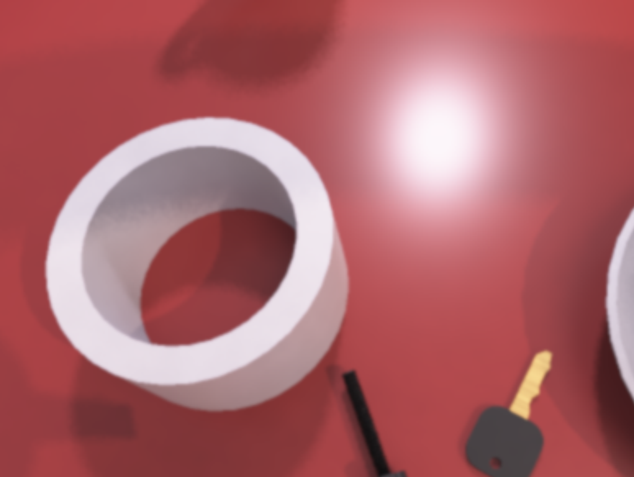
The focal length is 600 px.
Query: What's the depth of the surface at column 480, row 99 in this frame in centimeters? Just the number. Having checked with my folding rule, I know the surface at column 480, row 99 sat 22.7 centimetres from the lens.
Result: 22.7
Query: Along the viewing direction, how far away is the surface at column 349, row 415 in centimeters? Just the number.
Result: 18.4
